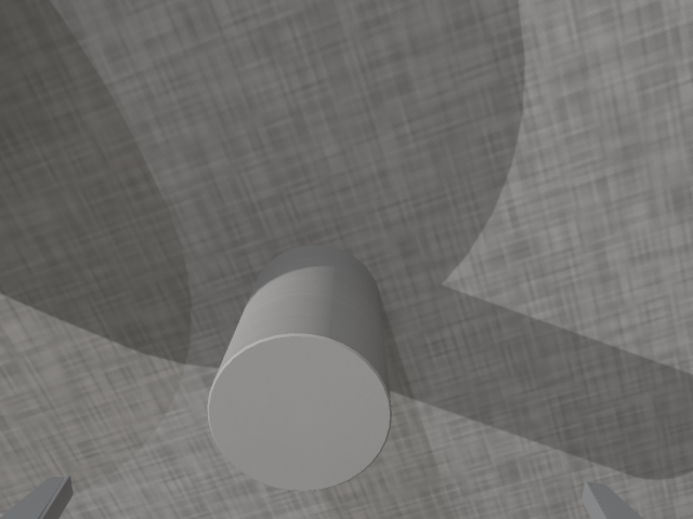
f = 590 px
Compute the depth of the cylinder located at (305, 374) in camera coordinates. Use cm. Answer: 12.8 centimetres
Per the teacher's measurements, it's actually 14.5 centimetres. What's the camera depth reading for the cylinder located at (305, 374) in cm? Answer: 14.5 centimetres
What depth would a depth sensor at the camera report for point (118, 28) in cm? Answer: 18.5 centimetres
